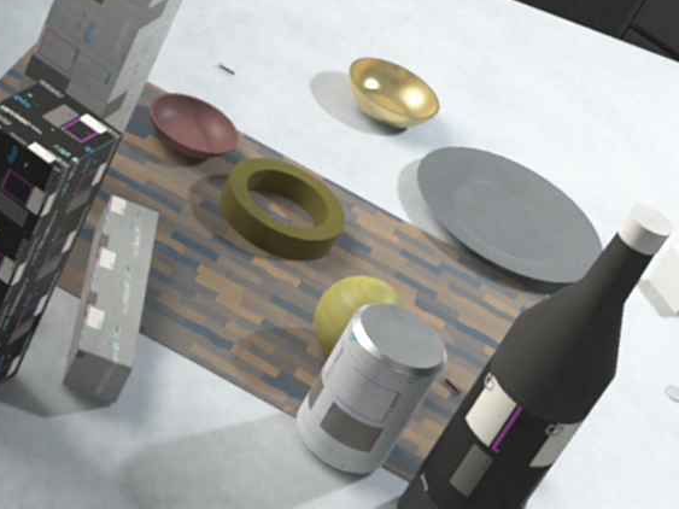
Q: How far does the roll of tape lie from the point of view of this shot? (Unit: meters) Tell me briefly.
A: Maybe 1.522 m.
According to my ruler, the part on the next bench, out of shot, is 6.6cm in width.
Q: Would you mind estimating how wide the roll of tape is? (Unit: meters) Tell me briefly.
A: Looks like 0.104 m.
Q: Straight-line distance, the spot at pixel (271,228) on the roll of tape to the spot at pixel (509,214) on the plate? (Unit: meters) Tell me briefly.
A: Close to 0.31 m.
